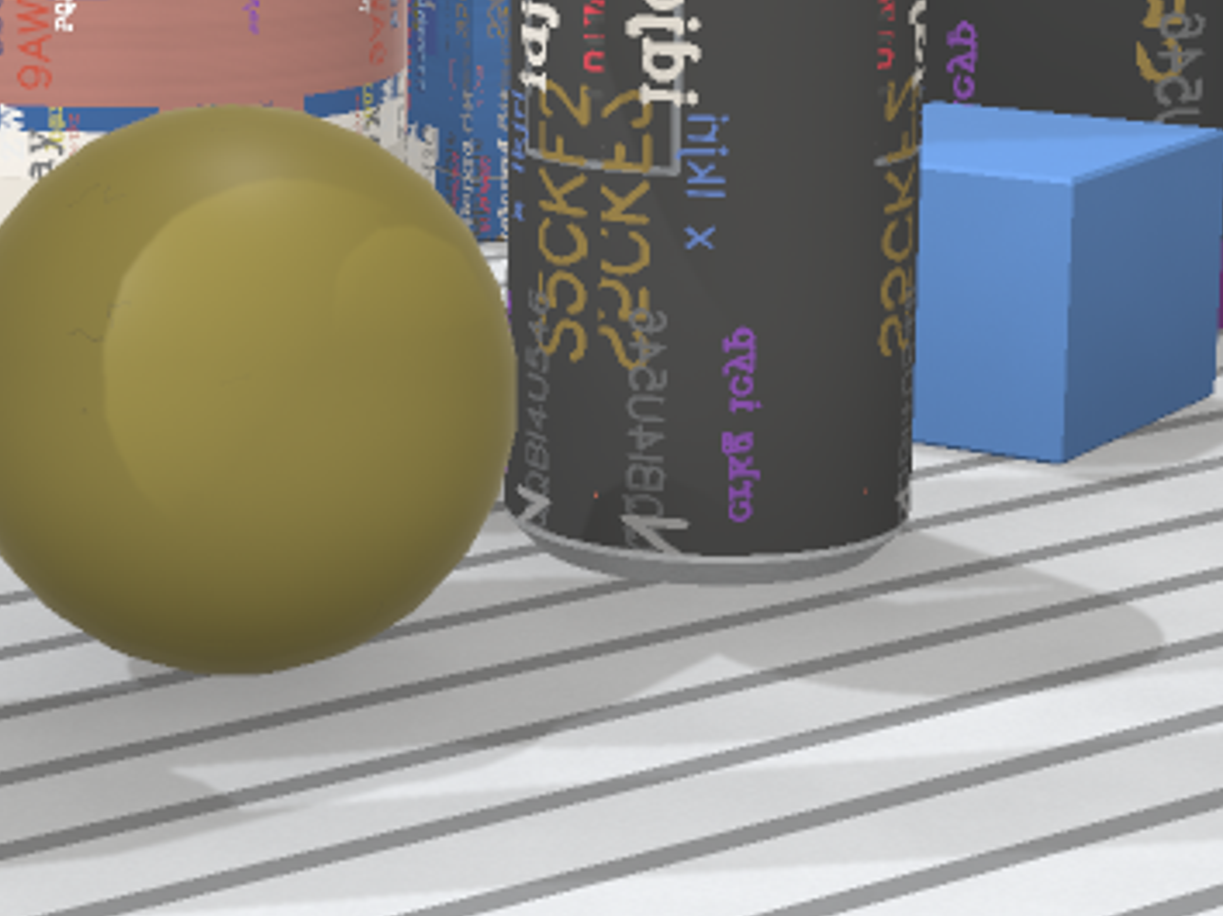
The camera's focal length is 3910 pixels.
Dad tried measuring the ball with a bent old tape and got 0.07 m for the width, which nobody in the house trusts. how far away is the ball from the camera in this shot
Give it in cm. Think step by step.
Physical span ≈ 6.5 cm
Endpoints: (31, 591), (434, 187)
Apparent span = √((434 - 31)² + (591 - 187)²) = 571 px
Depth = focal length · physical span / apparent span = 3910 · 6.5 / 571 = 44.5 cm
